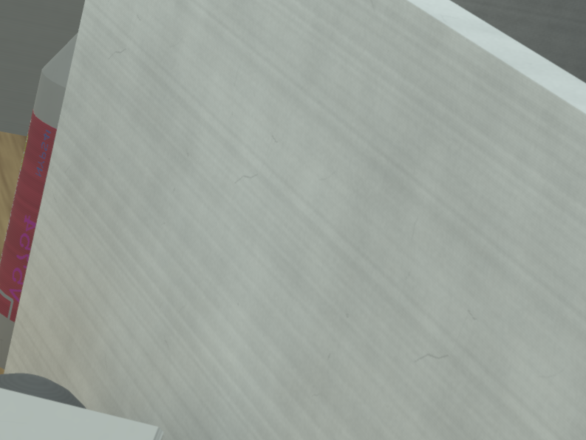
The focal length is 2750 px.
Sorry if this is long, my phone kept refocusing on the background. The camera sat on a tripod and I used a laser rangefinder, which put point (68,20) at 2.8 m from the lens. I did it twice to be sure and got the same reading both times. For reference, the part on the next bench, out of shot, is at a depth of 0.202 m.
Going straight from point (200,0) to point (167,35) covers 0.027 m.
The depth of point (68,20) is 2.8 m.
